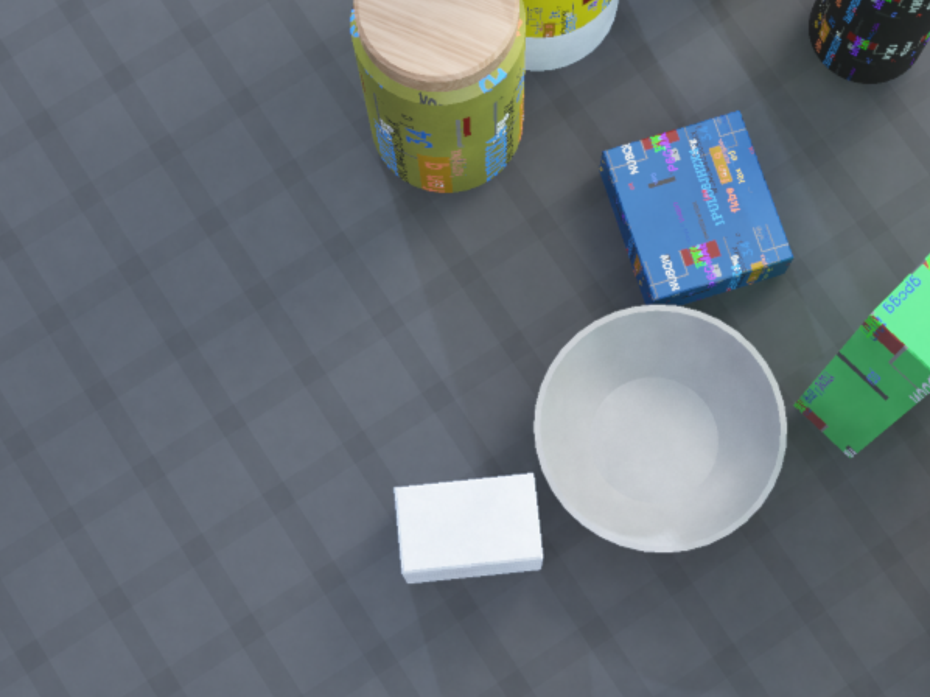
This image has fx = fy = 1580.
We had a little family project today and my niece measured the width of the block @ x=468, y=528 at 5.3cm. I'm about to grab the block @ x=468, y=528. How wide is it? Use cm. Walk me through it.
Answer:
True span ~ 5.3 cm (your figure)
No estimate is needed, so the answer is 5.3 cm.
